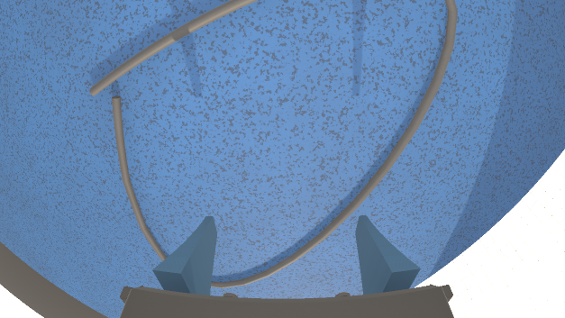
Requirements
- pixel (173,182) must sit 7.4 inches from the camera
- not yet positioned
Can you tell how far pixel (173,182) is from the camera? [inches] Roughly 5.7 inches from the viewpoint.
